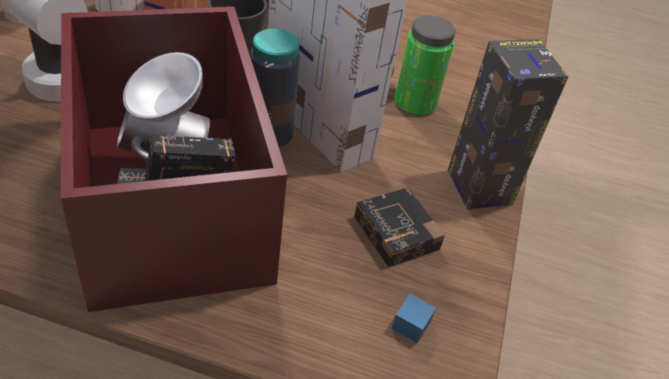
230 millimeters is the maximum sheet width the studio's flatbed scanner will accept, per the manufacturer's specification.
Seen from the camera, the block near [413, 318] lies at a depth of 717 millimeters.
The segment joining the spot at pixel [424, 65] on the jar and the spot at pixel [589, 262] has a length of 982 millimeters.
